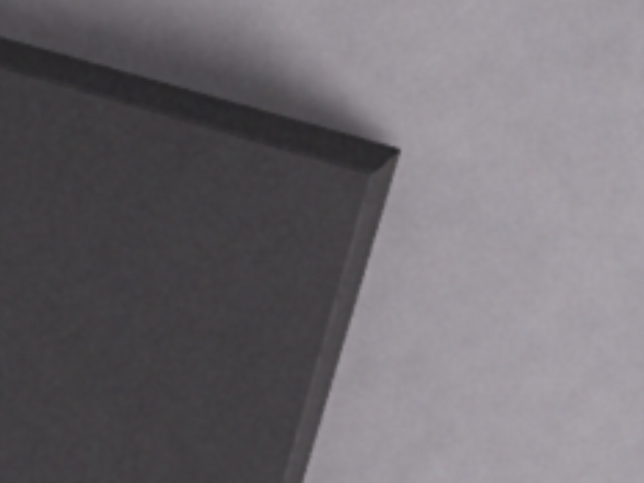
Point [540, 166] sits 0.19 m from the camera.
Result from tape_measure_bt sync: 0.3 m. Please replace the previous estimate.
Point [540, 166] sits 0.3 m from the camera.
